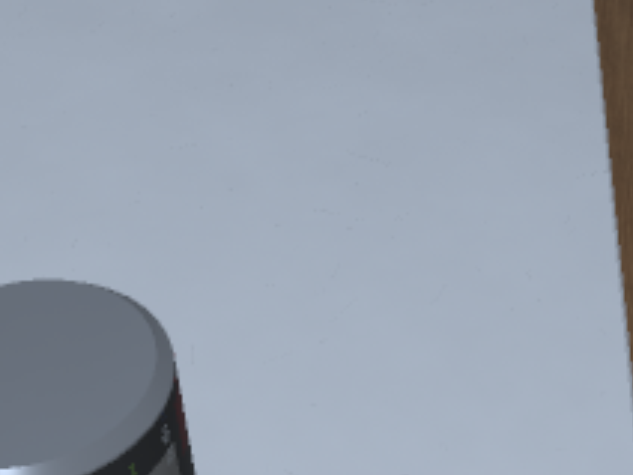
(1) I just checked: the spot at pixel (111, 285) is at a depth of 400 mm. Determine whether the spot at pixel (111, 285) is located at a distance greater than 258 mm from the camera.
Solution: Yes.
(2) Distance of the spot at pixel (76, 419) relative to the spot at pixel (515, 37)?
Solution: 356 mm.
